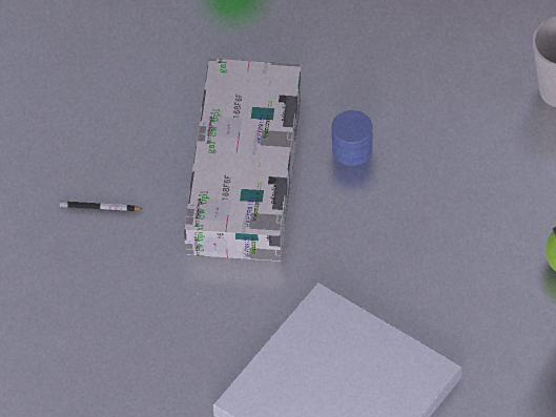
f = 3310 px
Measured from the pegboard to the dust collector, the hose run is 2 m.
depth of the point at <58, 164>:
3.9 m.
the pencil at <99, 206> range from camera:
3.9 m.
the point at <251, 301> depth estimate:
3.8 m.
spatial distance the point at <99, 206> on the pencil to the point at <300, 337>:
0.3 m.
